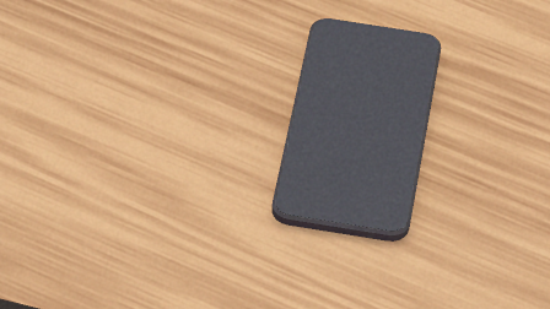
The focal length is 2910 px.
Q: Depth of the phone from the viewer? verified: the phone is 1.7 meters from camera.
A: 1.7 meters
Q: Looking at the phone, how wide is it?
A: 0.08 meters
